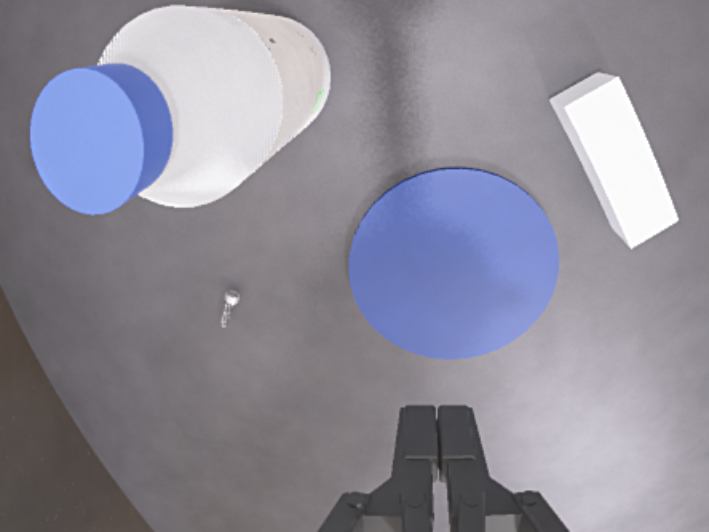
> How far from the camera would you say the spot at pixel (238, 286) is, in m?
0.261 m
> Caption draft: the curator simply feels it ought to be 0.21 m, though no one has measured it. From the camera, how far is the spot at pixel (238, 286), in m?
0.261 m
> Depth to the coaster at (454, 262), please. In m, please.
0.236 m
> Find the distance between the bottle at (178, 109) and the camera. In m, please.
0.102 m
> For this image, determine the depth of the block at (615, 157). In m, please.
0.184 m
